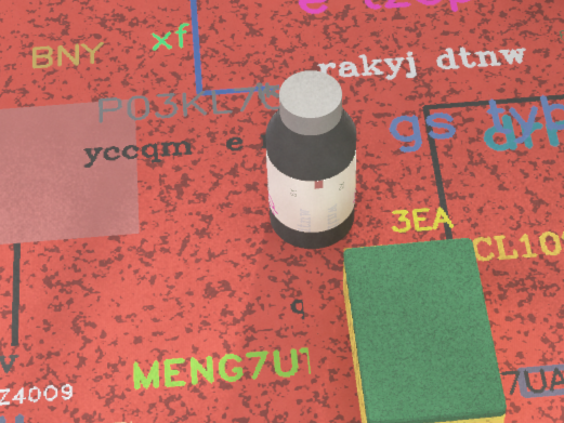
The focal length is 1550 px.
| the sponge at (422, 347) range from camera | 73 cm |
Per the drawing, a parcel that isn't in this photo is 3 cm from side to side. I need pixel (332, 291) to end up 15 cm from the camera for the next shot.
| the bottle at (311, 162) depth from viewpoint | 75 cm |
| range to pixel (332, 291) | 79 cm |
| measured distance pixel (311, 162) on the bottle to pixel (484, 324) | 11 cm |
